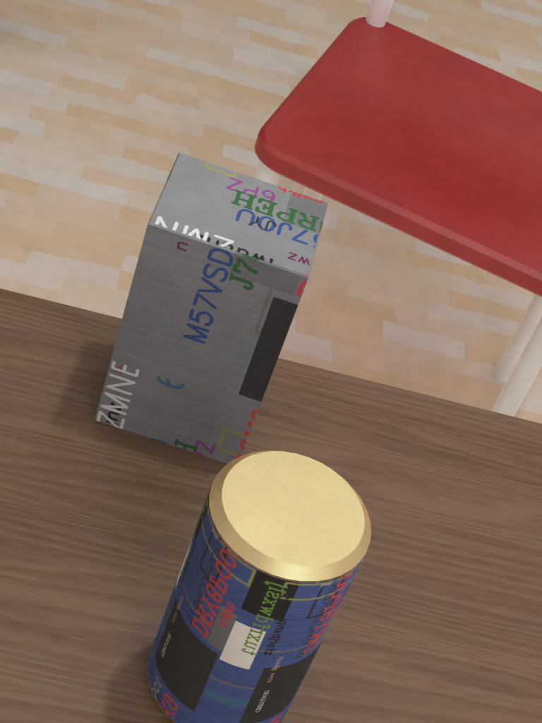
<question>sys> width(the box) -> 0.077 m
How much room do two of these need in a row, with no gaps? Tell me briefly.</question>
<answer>It works out to 0.154 m.</answer>
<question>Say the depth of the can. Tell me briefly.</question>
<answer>0.537 m.</answer>
